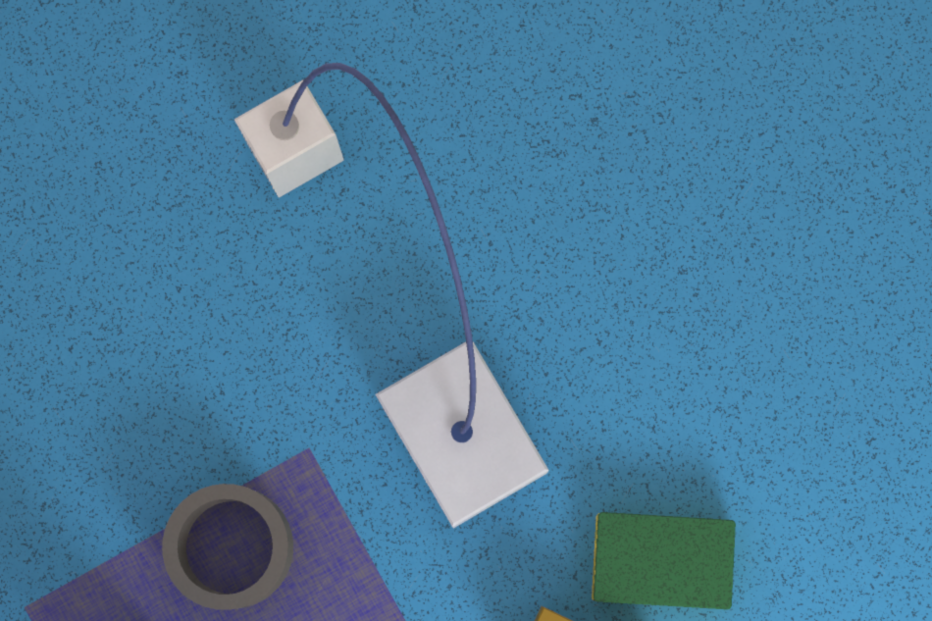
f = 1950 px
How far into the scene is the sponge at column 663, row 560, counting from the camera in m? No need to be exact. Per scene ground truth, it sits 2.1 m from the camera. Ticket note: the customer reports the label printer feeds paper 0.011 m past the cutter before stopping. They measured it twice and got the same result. 2.1 m
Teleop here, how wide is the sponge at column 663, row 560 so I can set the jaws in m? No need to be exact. 0.1 m
